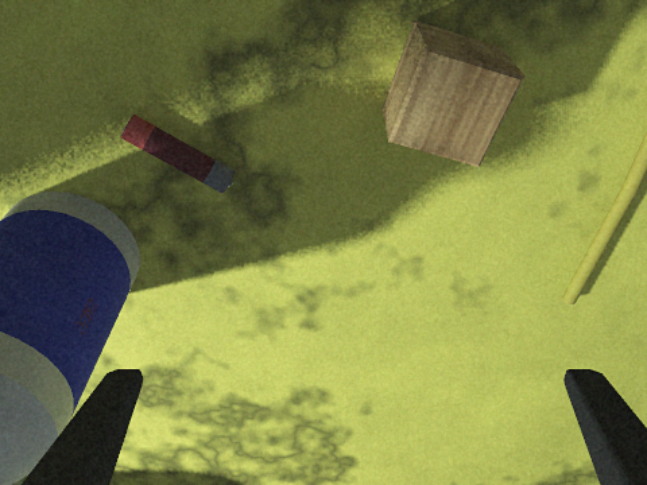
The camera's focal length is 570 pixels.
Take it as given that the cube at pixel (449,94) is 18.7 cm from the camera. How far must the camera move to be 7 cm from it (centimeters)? 11.7 cm
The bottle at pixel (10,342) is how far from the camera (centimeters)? around 18.2 cm
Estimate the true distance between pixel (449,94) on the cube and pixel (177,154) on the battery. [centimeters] around 10.8 cm
